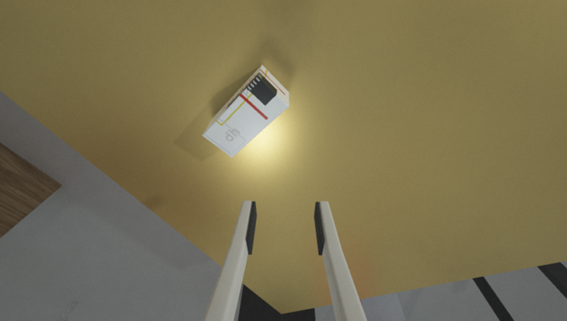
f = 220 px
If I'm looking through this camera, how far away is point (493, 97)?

230 mm

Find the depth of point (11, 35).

203 mm

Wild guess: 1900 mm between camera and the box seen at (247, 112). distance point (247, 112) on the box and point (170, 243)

1692 mm

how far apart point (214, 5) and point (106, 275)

2447 mm

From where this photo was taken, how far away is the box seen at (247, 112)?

203 mm

